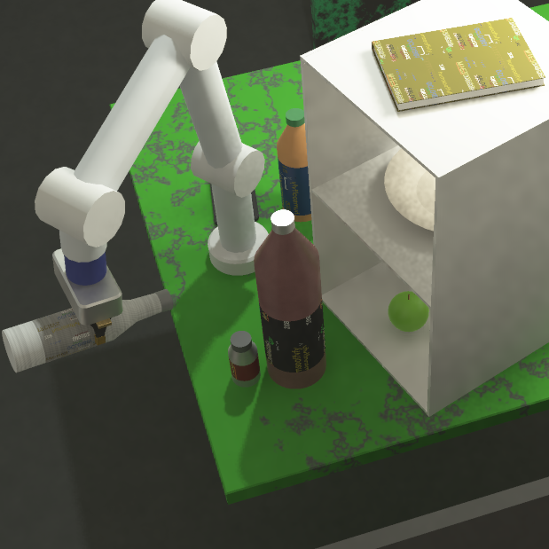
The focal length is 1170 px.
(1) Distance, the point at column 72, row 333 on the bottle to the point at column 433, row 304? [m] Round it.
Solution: around 0.5 meters
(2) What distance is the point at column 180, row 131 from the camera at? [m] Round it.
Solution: around 2.1 meters
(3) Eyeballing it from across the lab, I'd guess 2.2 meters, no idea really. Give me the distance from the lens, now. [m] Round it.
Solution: around 2.1 meters
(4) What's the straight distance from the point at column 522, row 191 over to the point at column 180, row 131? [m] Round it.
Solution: around 0.8 meters
